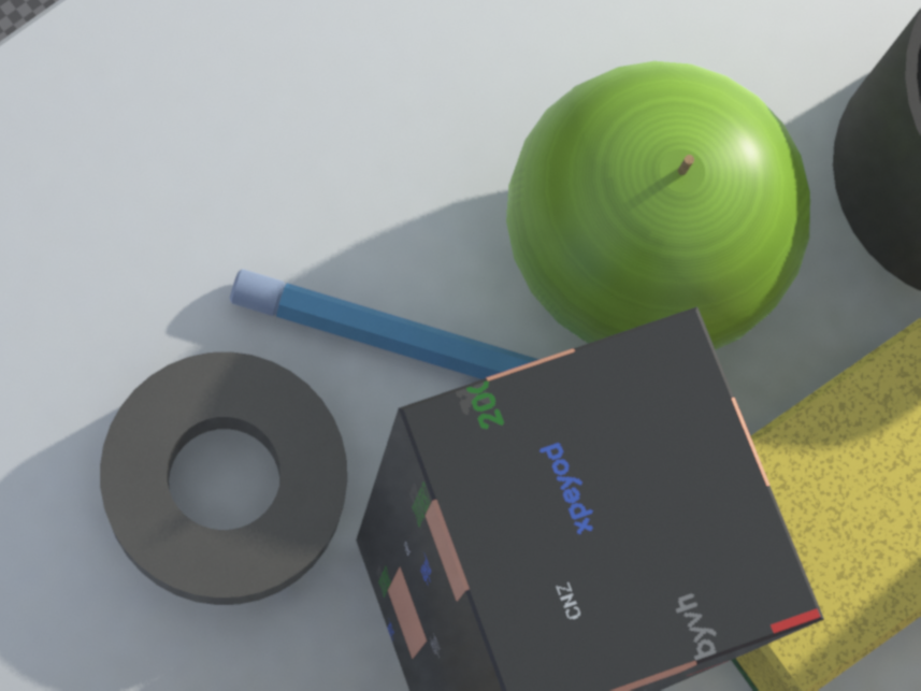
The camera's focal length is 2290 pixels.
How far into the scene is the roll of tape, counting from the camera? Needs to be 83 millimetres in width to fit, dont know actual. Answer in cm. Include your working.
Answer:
True size ≈ 6.9 cm
Endpoints: (100, 478), (347, 478)
Apparent size = 347 - 100 = 247 px
Distance = focal length × true size / apparent size = 2290 × 6.9 / 247 = 64.0 cm
